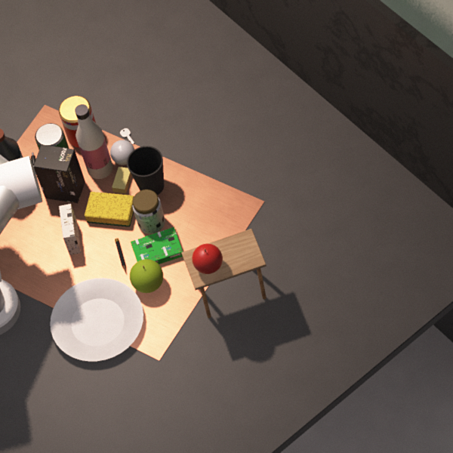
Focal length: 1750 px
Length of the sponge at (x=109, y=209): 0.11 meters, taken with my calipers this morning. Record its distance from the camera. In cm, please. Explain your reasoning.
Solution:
Physical size: about 11.0 cm (as stated)
Edge pixels: (87, 206), (133, 211)
Apparent size = sqrt((133 - 87)^2 + (211 - 206)^2) = 46 px
Distance from the camera = focal length * physical size / apparent size = 1750 * 11.0 / 46 = 418.5 cm
